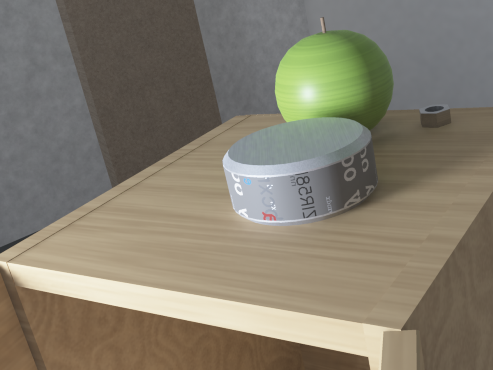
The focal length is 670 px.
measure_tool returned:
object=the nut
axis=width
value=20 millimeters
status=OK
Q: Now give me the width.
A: 20 millimeters, as you mentioned.
